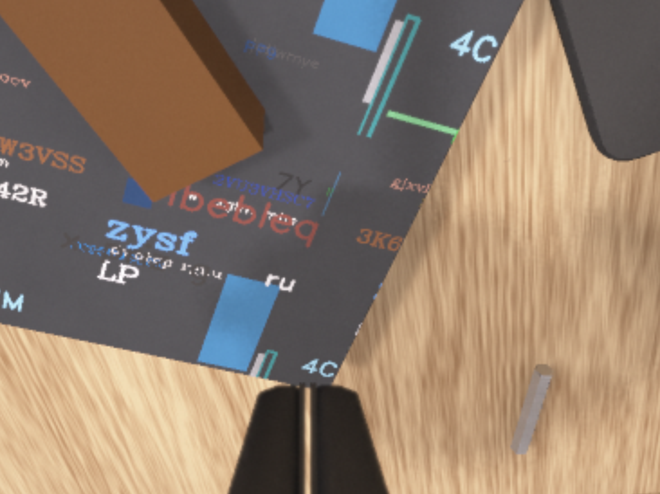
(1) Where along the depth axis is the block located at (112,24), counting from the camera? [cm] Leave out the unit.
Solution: 17.7
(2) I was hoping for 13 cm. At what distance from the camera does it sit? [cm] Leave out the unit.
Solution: 17.7
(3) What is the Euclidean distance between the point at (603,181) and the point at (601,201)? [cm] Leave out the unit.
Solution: 0.7
